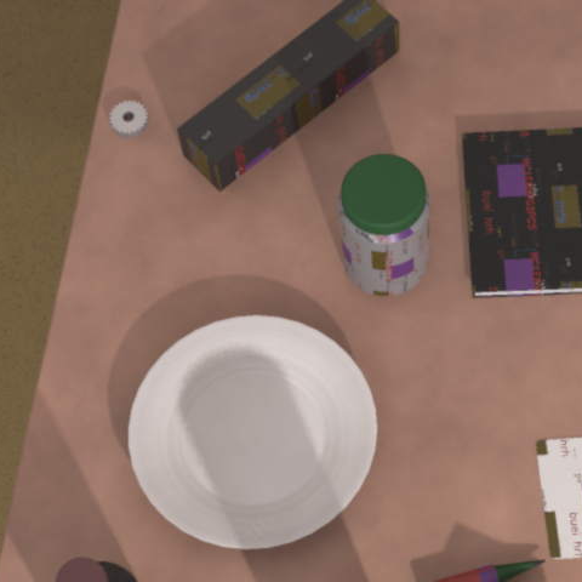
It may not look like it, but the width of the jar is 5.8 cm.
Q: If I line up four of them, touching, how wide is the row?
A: Going by the figure you gave, it's 23.2 cm.
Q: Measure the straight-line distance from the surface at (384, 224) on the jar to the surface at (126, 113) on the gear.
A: The direct distance between the surface at (384, 224) on the jar and the surface at (126, 113) on the gear works out to 26.2 cm.
